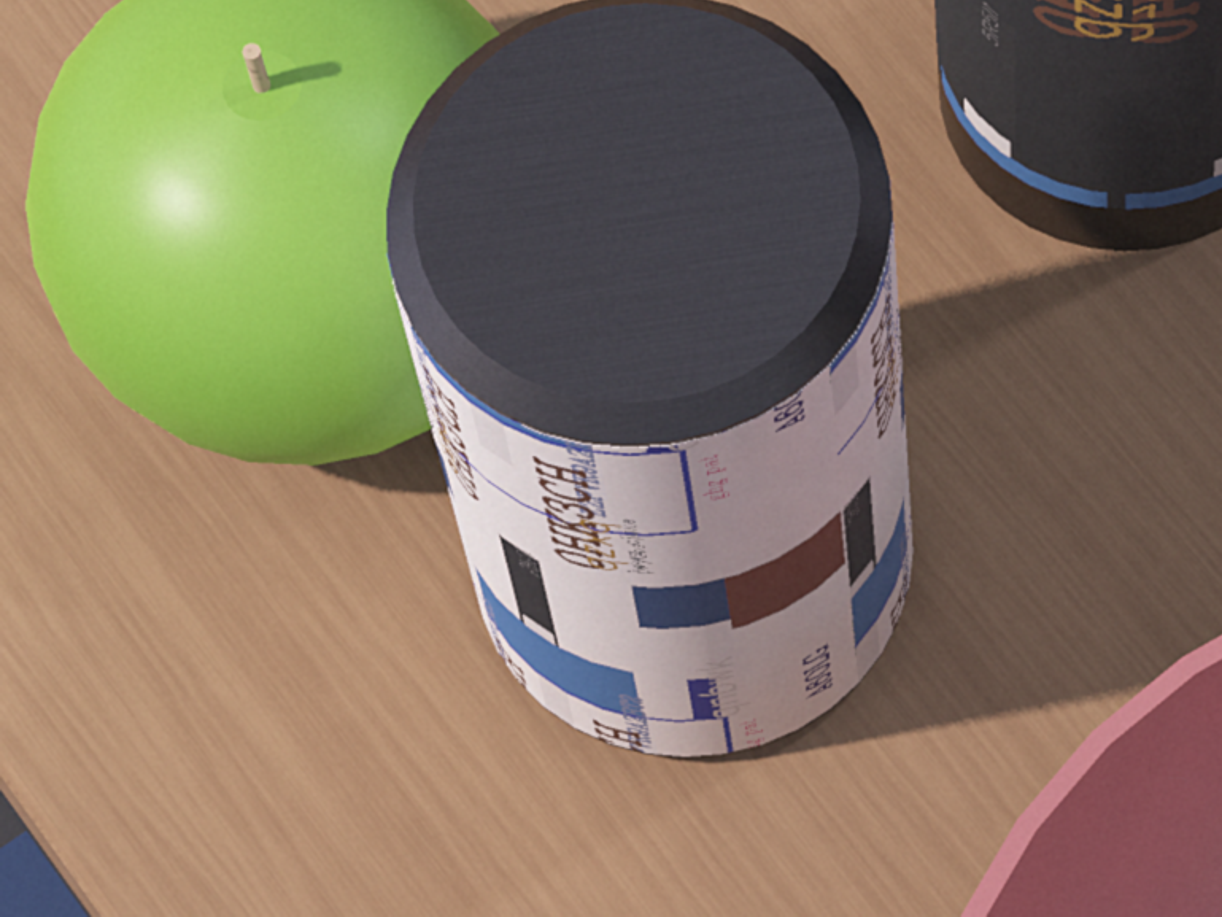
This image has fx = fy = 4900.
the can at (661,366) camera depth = 624 millimeters
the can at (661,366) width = 64 millimeters
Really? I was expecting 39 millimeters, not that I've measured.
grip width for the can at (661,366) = 64 millimeters
